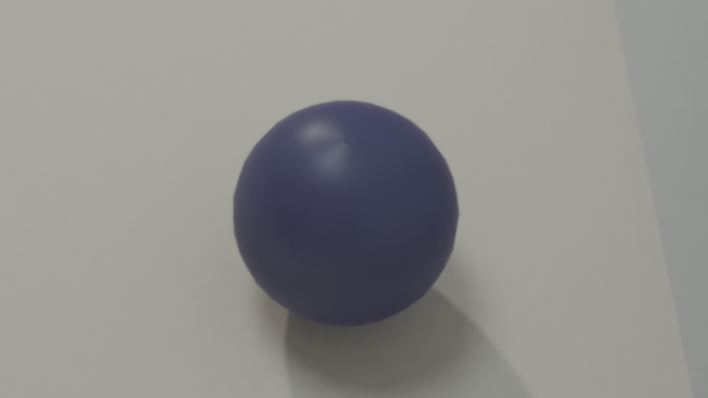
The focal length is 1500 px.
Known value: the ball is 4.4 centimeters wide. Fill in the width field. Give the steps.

Physical size ≈ 4.4 cm, as given
Answer: 4.4 cm
